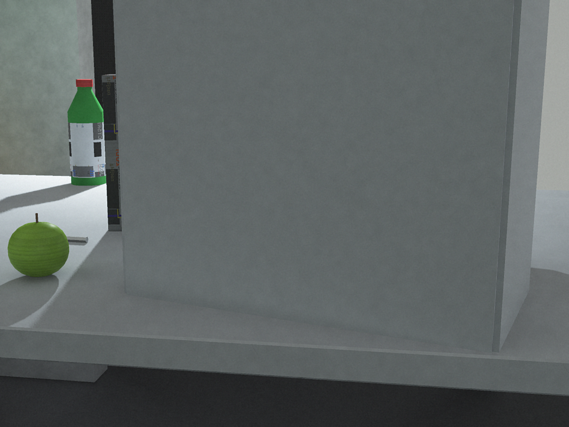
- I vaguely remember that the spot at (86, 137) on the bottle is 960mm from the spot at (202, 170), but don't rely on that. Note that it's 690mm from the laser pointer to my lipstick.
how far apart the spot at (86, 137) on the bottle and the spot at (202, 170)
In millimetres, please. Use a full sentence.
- Between the spot at (86, 137) on the bottle and the spot at (202, 170), the distance is 749mm.
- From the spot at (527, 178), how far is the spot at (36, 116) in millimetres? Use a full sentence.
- The distance from the spot at (527, 178) to the spot at (36, 116) is 2071mm.
